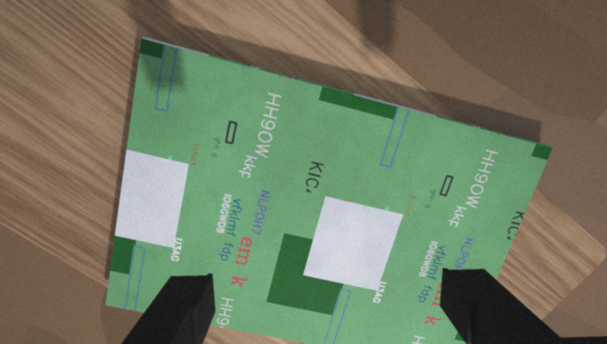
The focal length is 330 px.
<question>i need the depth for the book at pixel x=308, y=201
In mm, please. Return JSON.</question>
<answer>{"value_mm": 180}</answer>
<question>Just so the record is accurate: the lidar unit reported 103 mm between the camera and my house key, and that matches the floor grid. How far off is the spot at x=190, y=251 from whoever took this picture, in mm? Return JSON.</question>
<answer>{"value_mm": 184}</answer>
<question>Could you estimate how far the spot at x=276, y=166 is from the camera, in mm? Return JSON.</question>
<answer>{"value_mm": 175}</answer>
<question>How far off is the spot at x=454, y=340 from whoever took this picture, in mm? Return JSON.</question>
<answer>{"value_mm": 205}</answer>
